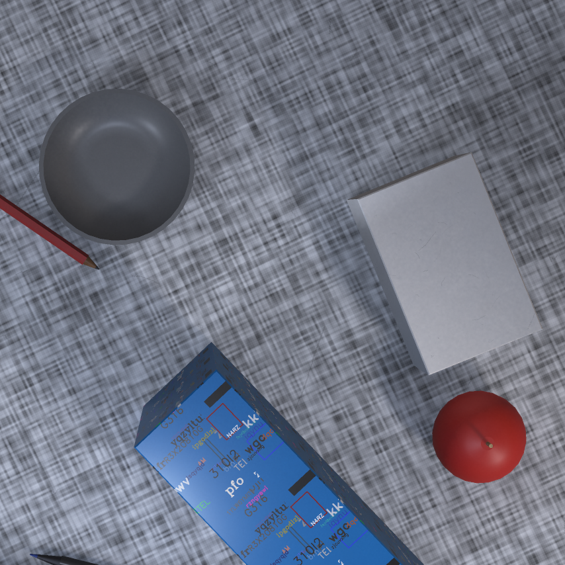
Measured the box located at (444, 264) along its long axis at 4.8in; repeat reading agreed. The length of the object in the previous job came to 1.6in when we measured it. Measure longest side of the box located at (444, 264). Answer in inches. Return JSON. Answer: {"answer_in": 4.8}
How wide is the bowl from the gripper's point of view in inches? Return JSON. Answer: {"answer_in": 4}
